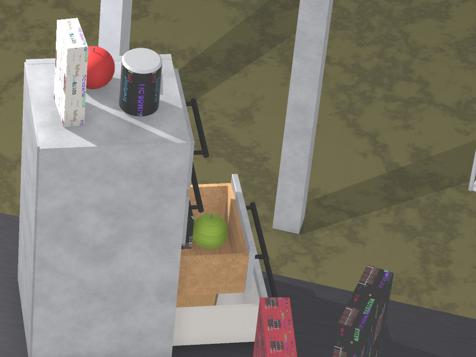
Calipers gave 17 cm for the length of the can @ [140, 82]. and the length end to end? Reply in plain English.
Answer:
The longest visible dimension of the can @ [140, 82] is 17 cm.
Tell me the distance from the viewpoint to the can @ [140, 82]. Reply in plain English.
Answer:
Along the camera's viewing axis, the can @ [140, 82] is 603 cm out.
